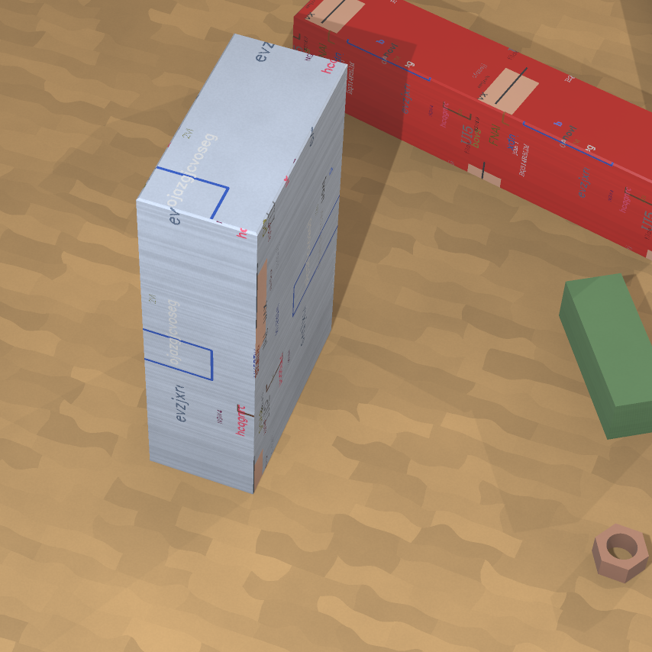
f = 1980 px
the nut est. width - 2.2 cm
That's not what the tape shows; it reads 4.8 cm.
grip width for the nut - 4.8 cm
